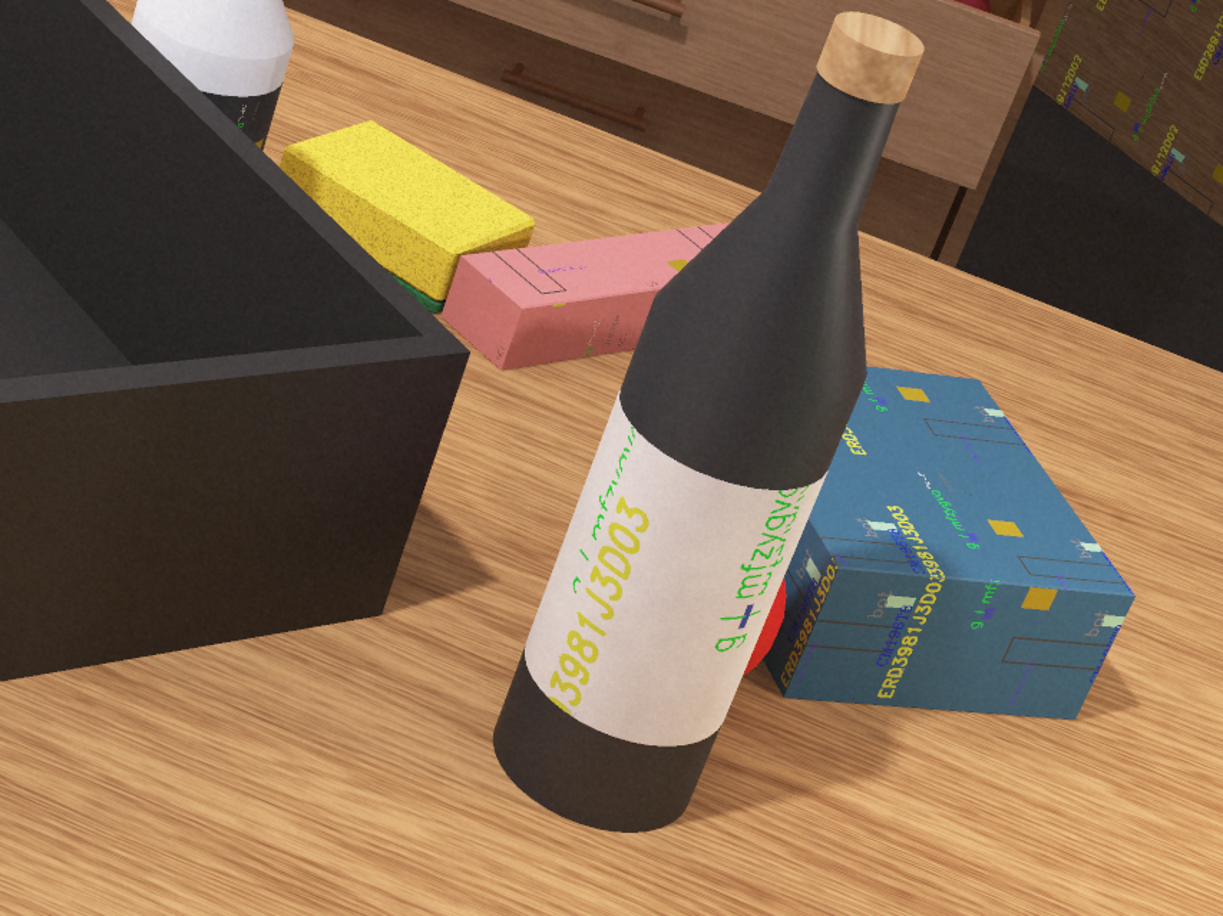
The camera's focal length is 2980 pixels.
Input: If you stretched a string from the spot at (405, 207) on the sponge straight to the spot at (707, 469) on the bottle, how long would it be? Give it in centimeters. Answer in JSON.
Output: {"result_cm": 40}
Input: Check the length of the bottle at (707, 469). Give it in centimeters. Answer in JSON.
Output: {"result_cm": 31}
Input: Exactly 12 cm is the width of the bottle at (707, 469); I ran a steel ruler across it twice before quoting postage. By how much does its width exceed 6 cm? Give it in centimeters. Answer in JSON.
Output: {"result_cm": 6}
